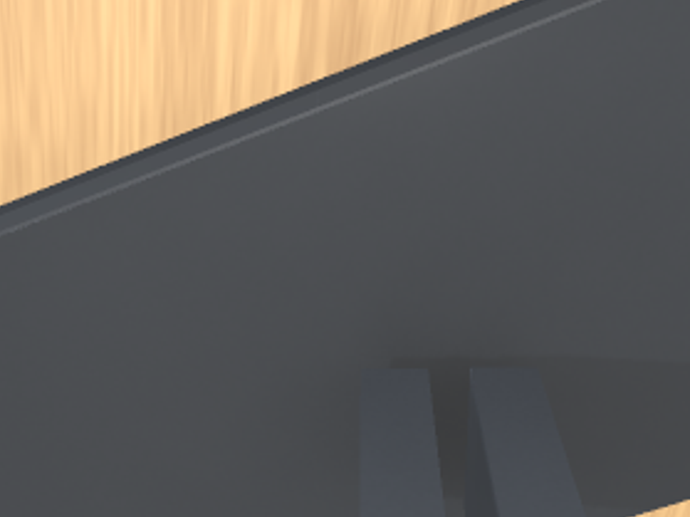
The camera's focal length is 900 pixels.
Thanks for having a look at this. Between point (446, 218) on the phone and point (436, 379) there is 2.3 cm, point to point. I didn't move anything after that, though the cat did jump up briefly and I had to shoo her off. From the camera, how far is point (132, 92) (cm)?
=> 11.1 cm
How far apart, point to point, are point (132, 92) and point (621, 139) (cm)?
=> 5.9 cm
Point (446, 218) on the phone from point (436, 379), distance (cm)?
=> 2.3 cm
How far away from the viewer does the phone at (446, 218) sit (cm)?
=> 10.9 cm
